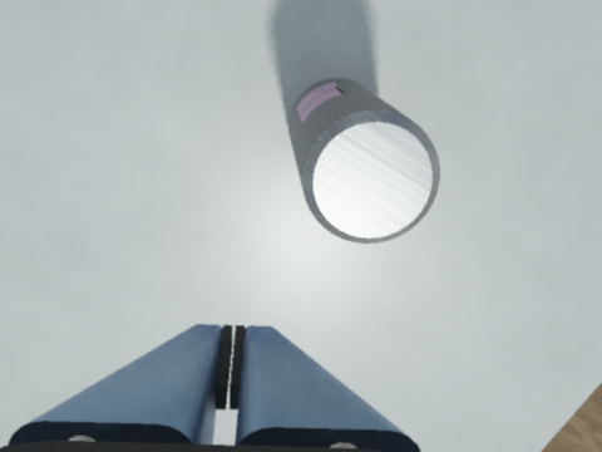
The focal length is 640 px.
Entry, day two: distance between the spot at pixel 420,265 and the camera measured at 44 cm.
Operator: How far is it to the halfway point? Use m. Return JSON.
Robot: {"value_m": 0.22}
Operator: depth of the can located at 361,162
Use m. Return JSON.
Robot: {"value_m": 0.265}
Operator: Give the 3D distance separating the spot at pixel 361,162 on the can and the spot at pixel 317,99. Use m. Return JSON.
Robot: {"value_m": 0.08}
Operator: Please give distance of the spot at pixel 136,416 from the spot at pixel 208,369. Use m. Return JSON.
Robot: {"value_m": 0.03}
